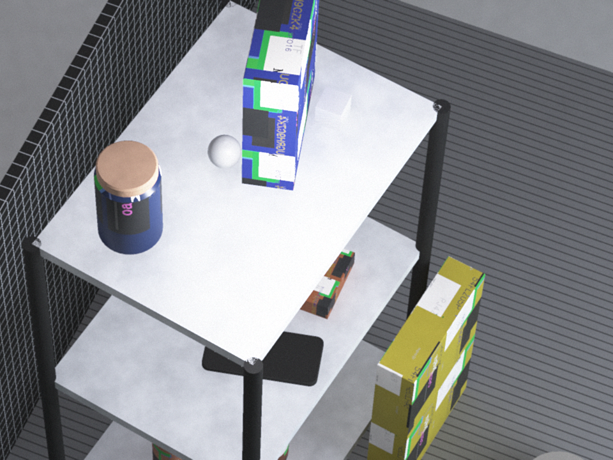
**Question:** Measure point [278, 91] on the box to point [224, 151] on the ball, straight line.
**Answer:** 0.17 meters

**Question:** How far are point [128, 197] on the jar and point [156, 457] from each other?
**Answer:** 0.66 meters

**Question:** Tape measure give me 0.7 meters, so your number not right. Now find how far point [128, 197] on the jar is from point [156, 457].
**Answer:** 0.7 meters

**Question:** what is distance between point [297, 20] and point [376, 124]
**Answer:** 0.24 meters

